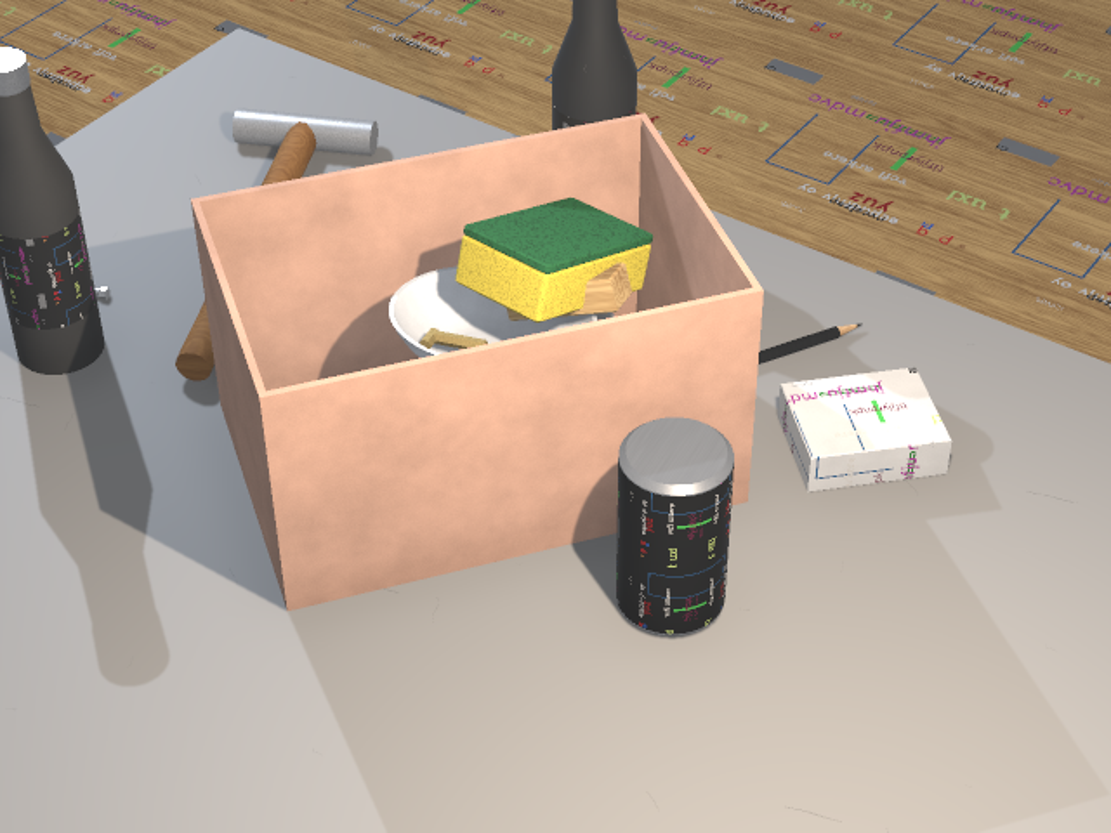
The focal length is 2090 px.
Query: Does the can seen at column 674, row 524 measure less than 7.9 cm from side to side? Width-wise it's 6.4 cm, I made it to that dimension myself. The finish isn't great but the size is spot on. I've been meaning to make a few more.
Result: yes
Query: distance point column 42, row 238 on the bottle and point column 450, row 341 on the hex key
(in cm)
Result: 28.6
